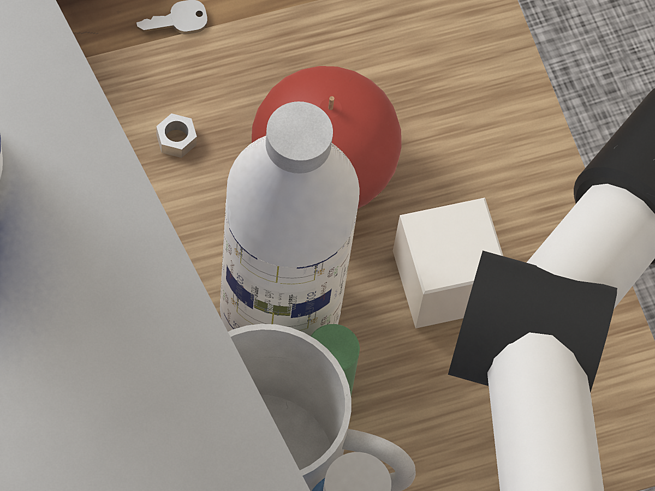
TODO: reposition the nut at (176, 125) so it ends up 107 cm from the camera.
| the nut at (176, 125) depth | 138.5 cm |
